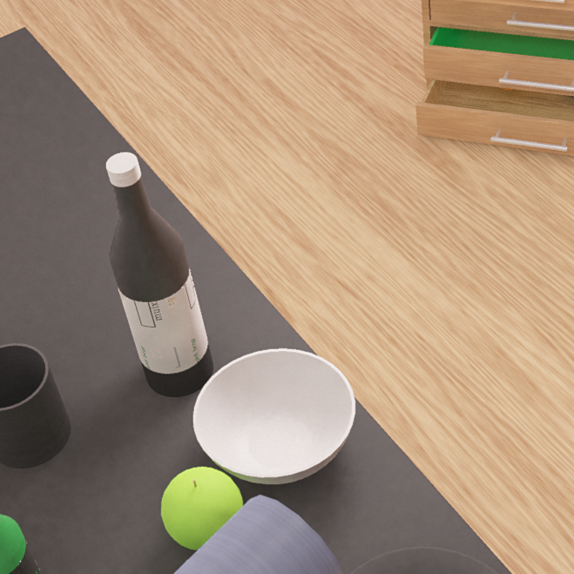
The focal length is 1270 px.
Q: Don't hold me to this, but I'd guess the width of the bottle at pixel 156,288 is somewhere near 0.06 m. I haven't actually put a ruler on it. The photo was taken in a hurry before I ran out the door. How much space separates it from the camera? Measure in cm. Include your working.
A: True size ≈ 7.4 cm
Endpoints: (116, 283), (188, 265)
Size in the image = √((188 - 116)² + (283 - 265)²) = 74 px
Depth = focal length · true size / size in the image = 1270 · 7.4 / 74 = 127.0 cm
